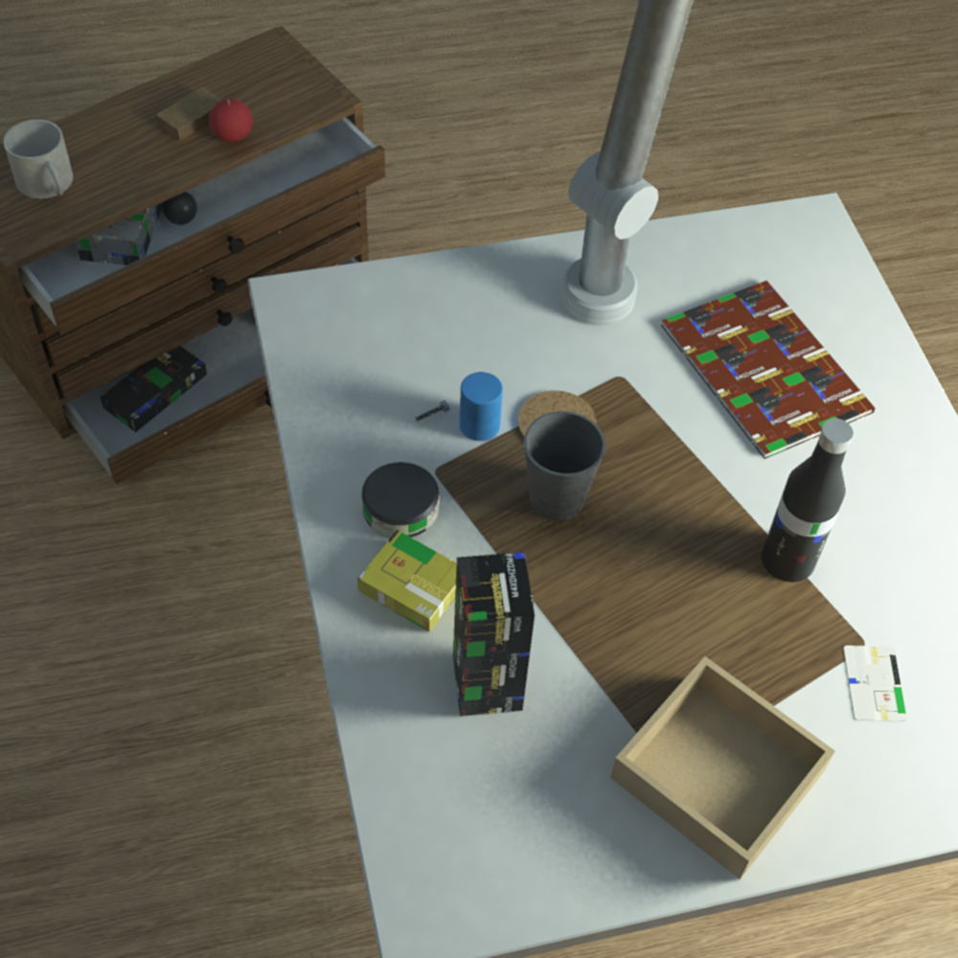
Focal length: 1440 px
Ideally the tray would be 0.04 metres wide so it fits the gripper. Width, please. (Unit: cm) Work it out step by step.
Distance: about 138.6 cm
Edge pixels: (656, 712), (789, 816)
Apparent size = sqrt((789 - 656)^2 + (816 - 712)^2) = 169 px
Actual size = distance * apparent size / focal length = 138.6 * 169 / 1440 = 16.3 cm
